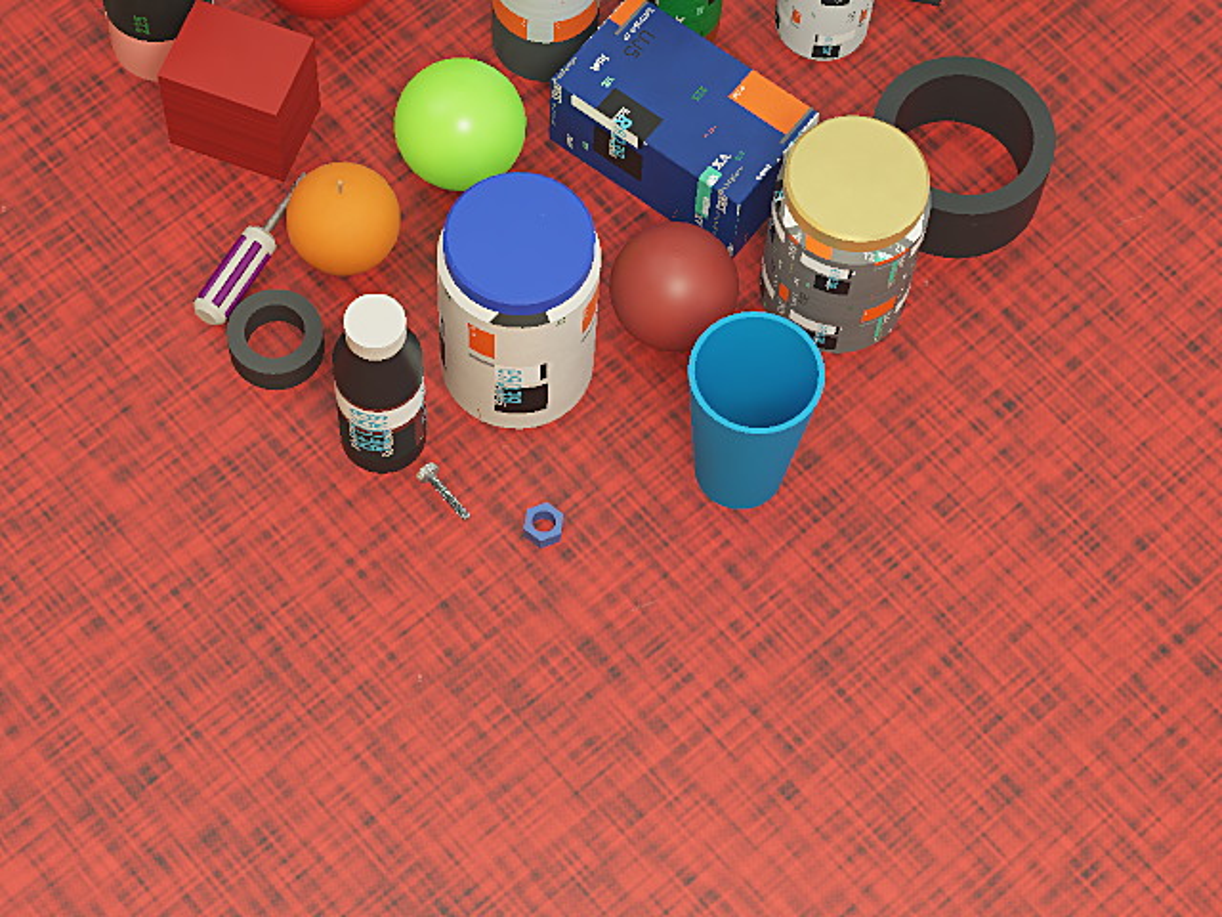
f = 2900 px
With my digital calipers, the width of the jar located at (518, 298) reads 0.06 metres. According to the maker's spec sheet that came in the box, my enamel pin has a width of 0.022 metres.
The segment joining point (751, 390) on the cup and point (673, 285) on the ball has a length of 0.05 metres.
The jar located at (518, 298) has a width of 0.06 metres.
